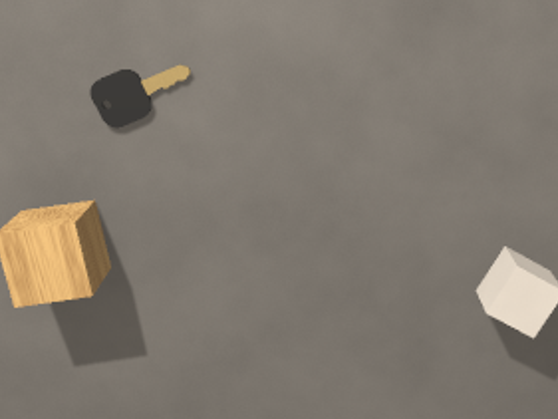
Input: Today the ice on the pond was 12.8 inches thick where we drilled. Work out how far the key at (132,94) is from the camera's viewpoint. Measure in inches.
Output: 15.1
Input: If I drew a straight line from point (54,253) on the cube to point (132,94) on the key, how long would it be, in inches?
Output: 3
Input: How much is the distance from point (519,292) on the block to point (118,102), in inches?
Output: 7.9
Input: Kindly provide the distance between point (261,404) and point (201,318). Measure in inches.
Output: 2.2
